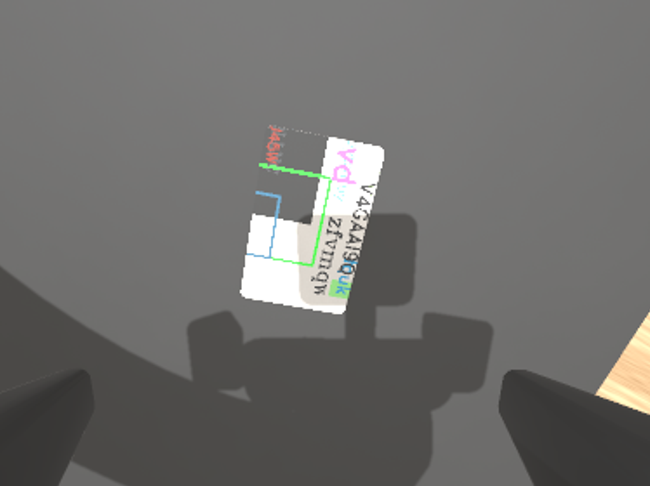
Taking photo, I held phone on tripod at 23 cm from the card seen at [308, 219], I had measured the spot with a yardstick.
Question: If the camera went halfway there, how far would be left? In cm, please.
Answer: 11.5 cm

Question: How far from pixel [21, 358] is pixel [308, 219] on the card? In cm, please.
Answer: 17.8 cm

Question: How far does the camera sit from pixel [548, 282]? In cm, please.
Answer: 24.5 cm

